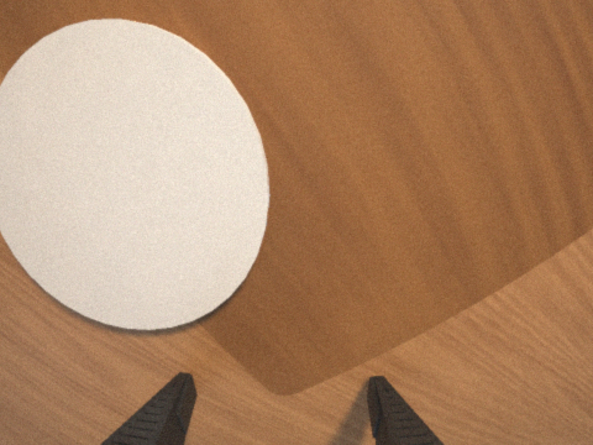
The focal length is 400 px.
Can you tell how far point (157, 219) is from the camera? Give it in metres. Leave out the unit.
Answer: 0.108
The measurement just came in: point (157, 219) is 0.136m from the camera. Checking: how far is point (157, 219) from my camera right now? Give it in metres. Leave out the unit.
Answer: 0.136
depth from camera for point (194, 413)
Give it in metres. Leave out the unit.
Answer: 0.187
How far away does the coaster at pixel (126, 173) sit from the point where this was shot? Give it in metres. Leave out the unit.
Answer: 0.129
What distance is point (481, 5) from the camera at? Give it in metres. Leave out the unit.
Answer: 0.107
